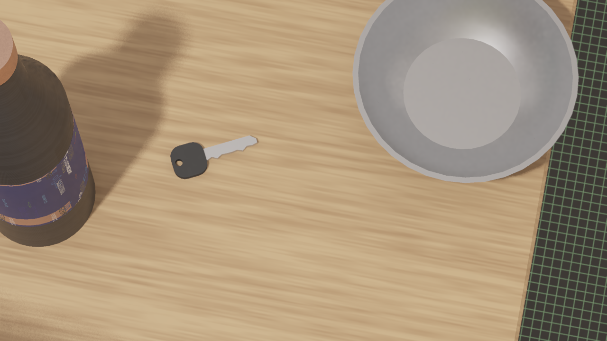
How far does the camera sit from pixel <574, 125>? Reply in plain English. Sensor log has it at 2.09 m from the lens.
The camera is separated from pixel <574, 125> by 2.09 m.
